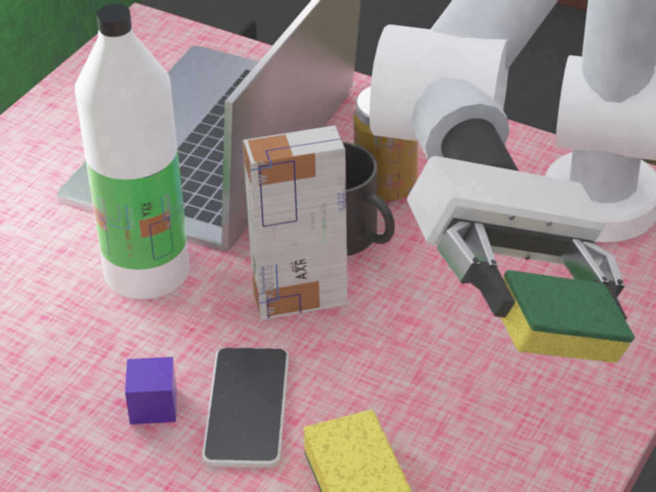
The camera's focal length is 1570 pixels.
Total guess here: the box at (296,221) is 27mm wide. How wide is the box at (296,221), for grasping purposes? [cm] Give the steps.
Distance: about 148.6 cm
Opposite edges: (249, 226), (346, 219)
Size in the image = sqrt((346 - 249)^2 + (226 - 219)^2) = 97 px
Physical size = distance * size in the image / focal length = 148.6 * 97 / 1570 = 9.2 cm
